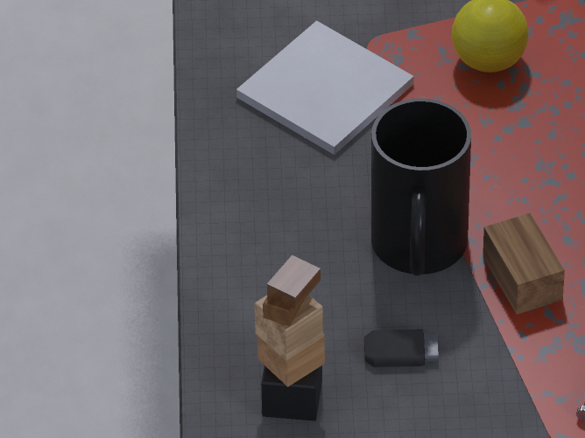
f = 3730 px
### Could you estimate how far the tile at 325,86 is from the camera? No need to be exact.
2.7 m

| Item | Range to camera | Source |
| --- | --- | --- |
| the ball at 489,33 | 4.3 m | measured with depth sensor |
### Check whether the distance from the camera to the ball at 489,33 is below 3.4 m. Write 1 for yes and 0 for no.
0

